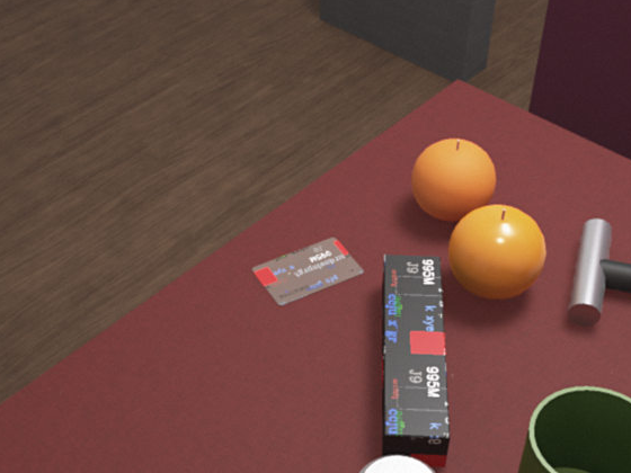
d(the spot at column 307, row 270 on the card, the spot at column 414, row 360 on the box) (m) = 0.165
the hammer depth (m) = 0.916
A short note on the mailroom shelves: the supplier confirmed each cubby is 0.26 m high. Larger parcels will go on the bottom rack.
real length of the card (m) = 0.083
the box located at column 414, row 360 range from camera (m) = 0.832
